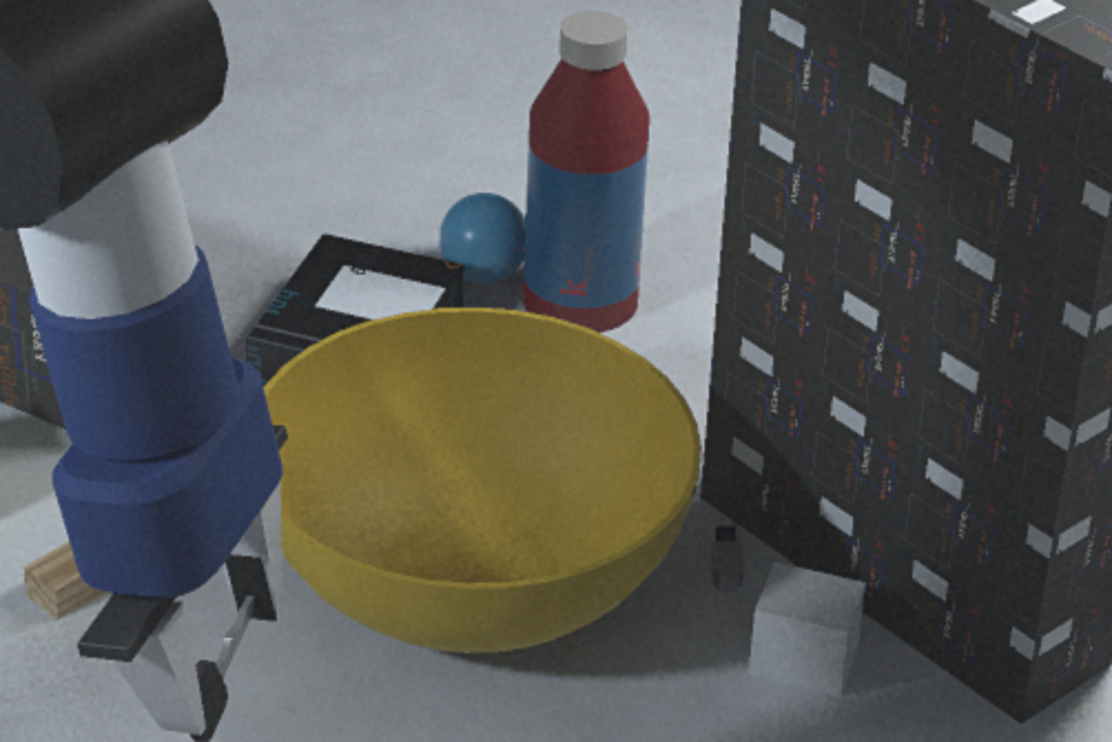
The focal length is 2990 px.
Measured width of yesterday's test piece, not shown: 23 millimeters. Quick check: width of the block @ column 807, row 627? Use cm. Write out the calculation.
Depth: about 118.1 cm
Opposite edges: (756, 617), (855, 640)
Size in the image = sqrt((855 - 756)^2 + (640 - 617)^2) = 102 px
Real size = depth * size in the image / focal length = 118.1 * 102 / 2990 = 4.0 cm
